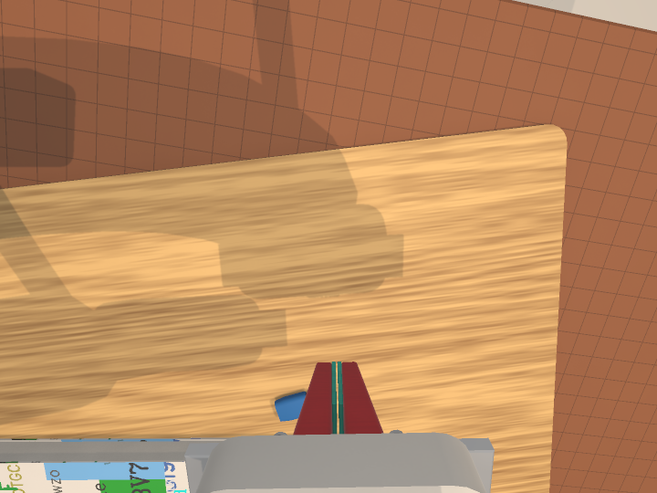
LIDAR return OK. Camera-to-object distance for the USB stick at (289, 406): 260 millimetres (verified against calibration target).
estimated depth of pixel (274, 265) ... 241 millimetres.
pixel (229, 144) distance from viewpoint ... 223 millimetres.
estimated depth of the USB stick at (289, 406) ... 260 millimetres.
